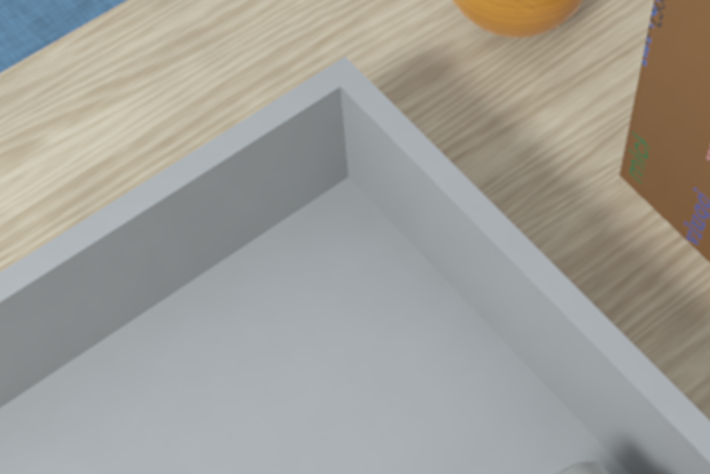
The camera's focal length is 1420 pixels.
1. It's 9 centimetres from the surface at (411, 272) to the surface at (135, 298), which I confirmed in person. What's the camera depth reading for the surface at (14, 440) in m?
0.449 m
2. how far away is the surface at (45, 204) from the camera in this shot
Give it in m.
0.497 m
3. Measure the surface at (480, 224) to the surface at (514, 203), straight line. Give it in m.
0.07 m
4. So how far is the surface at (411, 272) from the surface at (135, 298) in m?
0.09 m
